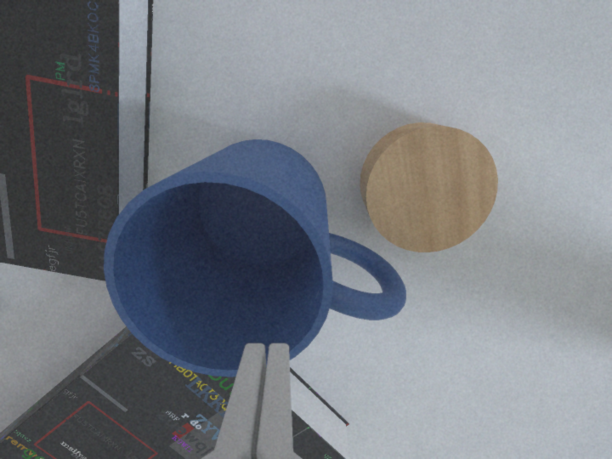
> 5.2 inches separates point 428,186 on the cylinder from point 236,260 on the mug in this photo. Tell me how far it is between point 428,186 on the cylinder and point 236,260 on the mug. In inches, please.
5.2
